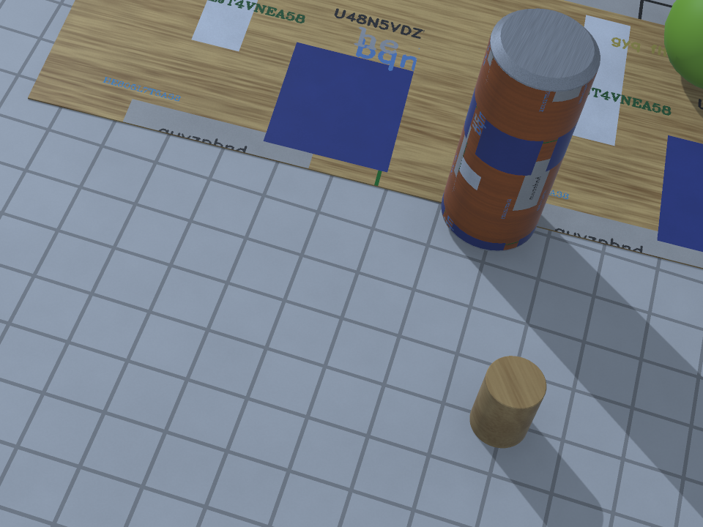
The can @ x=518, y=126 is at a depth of 678 mm.
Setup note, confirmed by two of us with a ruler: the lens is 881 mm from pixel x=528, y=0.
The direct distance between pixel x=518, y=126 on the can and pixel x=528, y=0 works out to 227 mm.
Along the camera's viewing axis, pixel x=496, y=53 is 663 mm out.
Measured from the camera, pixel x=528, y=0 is 881 mm away.
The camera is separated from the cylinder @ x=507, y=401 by 663 mm.
